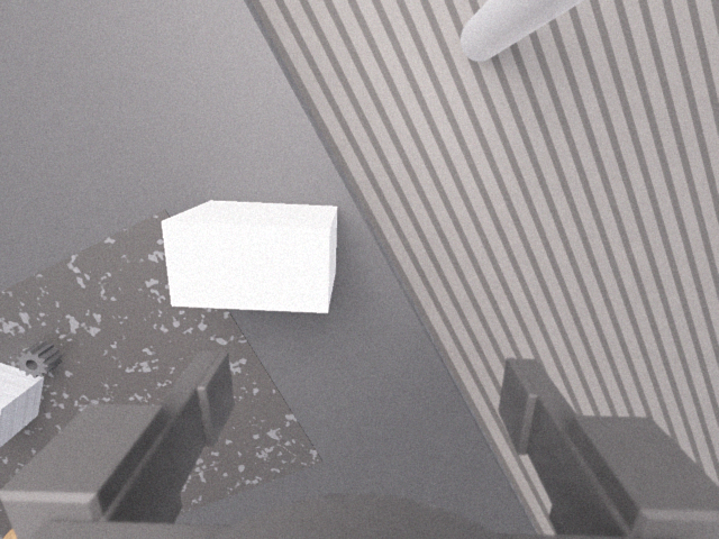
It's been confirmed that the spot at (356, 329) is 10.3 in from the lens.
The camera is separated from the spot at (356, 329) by 10.3 in.
